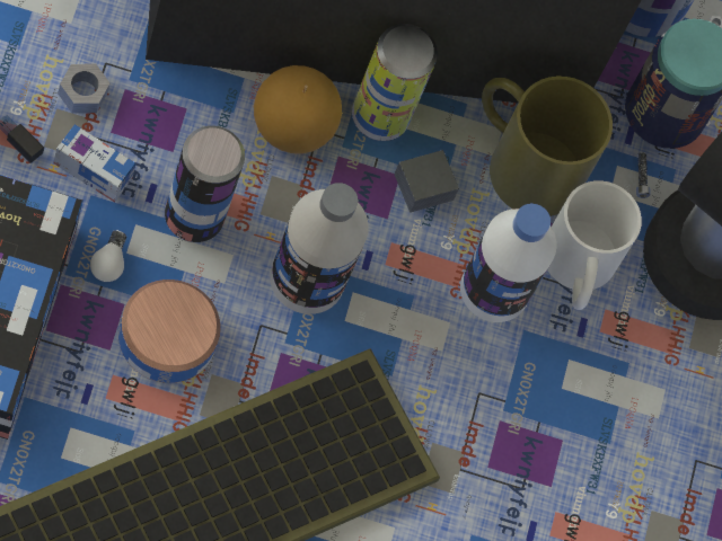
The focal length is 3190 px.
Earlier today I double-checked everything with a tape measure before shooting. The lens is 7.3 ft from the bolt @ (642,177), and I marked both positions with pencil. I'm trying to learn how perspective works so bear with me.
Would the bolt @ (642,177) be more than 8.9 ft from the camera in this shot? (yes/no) no
